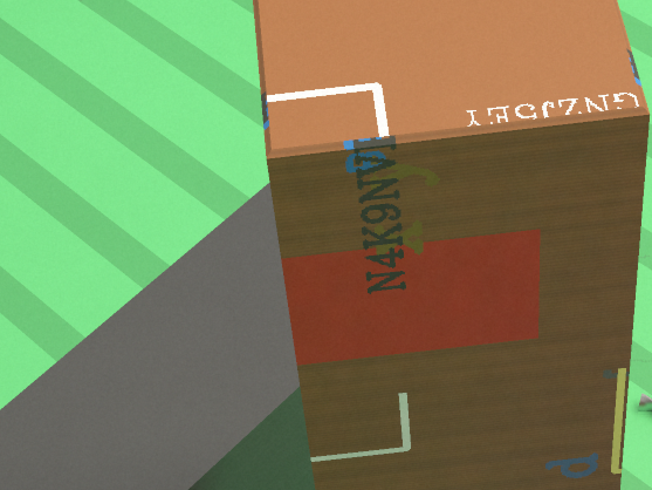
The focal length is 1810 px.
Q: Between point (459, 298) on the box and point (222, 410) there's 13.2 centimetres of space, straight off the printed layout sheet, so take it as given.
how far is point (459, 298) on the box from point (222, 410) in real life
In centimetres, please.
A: 13.2 centimetres
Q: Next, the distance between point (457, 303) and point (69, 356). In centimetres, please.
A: 15.4 centimetres
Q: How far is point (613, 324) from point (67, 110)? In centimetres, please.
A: 29.8 centimetres
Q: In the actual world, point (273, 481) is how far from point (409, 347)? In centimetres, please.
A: 13.7 centimetres
